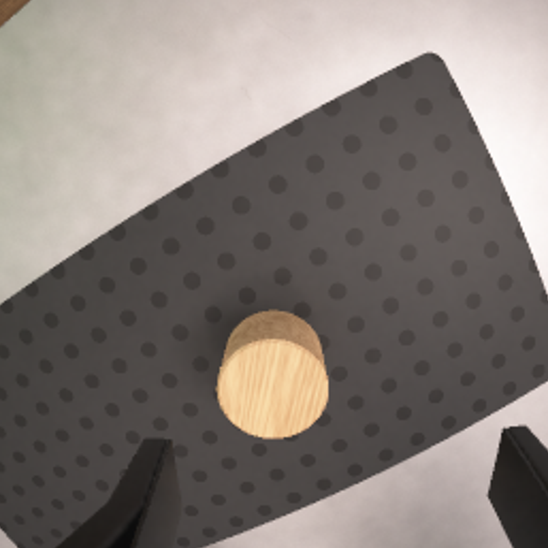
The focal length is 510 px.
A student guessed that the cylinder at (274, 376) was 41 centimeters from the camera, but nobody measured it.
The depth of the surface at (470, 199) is 26 centimeters.
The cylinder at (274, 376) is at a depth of 24 centimeters.
